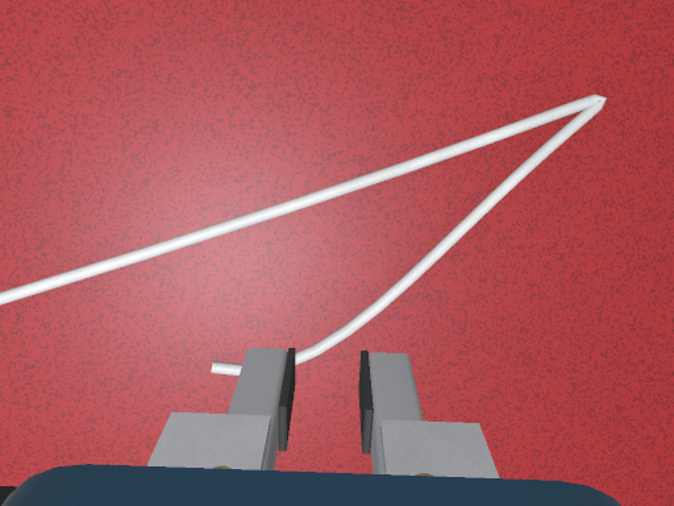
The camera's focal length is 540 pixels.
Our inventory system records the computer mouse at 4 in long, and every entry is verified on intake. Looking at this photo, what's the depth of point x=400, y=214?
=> Around 9.2 in
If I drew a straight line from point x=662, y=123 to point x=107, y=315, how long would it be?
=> Around 10.1 in
